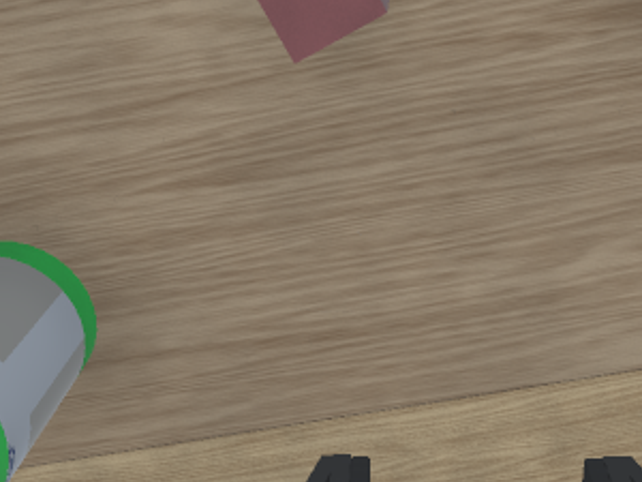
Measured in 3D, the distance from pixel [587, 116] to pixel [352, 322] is 118 millimetres.
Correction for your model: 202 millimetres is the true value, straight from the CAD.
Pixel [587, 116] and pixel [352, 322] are 202 millimetres apart.
